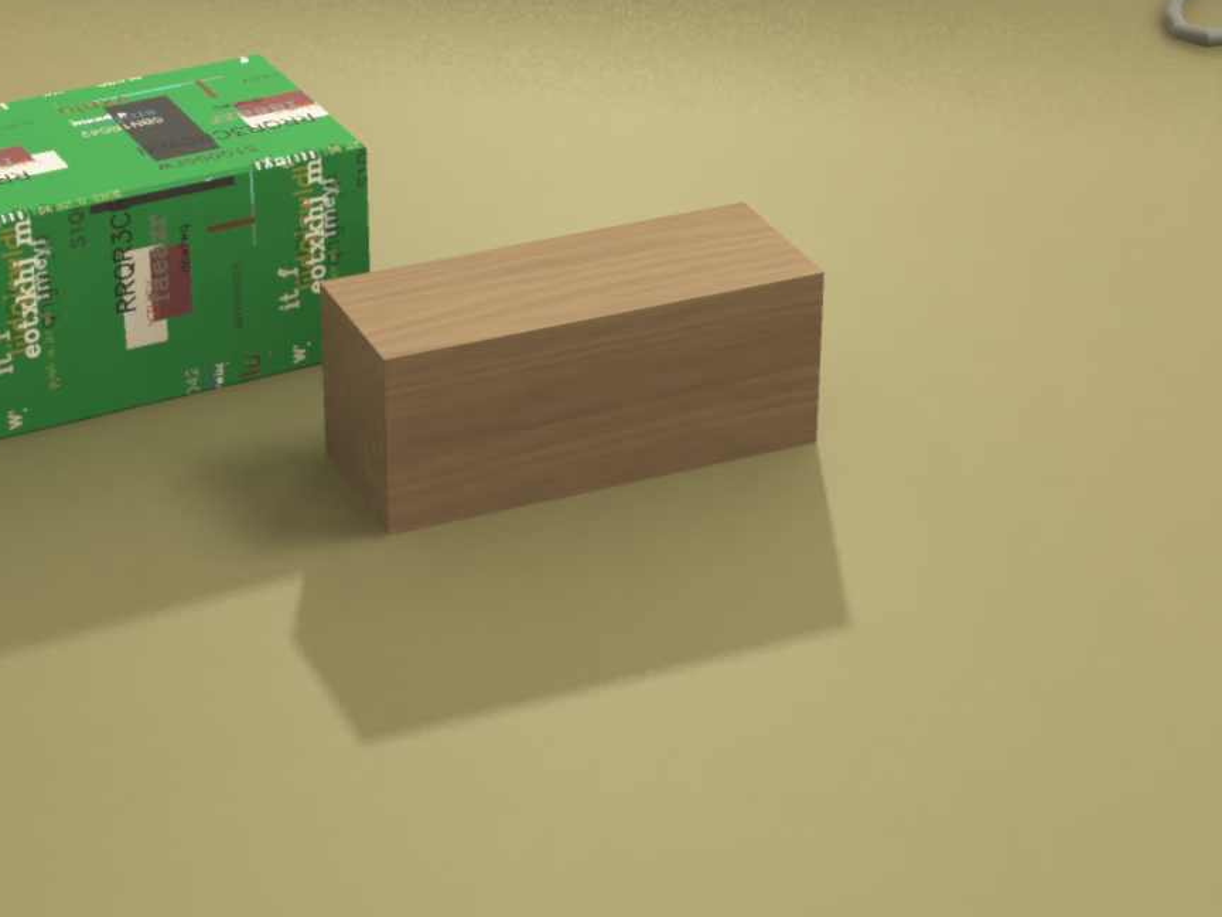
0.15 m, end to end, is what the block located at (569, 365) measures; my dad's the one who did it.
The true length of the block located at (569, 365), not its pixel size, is 0.15 m.
